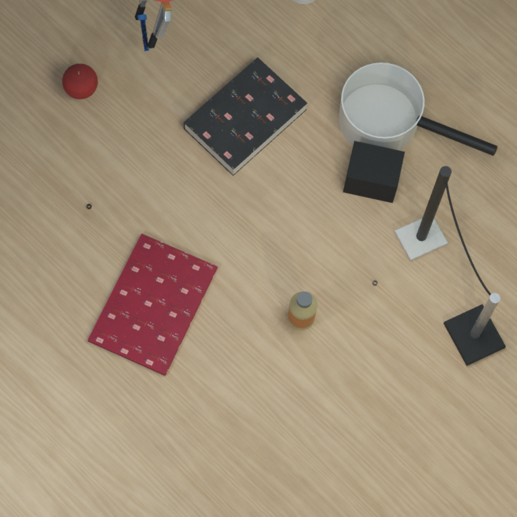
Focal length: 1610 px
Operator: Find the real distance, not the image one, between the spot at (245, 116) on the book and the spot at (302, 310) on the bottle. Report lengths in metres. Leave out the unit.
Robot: 0.46
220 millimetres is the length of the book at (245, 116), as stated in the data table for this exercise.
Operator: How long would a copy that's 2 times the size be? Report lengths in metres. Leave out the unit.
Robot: 0.44
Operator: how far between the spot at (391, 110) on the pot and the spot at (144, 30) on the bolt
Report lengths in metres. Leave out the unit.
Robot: 0.54
